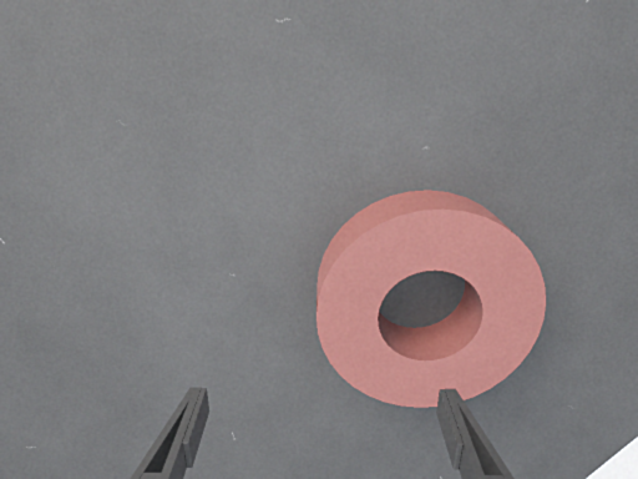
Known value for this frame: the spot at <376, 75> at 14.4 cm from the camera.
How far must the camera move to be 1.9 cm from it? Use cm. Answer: 12.5 cm
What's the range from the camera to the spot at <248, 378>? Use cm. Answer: 18.8 cm
